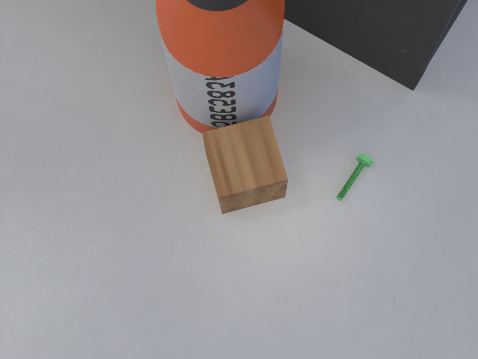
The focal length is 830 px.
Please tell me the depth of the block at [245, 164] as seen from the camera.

0.341 meters.

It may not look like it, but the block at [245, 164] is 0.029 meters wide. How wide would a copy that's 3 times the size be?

0.087 meters.

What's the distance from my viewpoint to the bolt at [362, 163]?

0.359 meters.

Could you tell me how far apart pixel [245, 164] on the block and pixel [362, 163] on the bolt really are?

0.056 meters.

